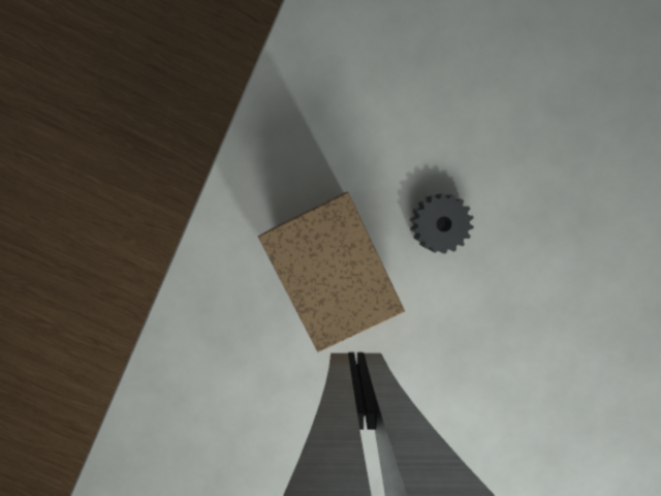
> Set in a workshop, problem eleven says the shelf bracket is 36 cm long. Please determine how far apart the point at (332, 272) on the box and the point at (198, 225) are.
Around 13.4 cm.
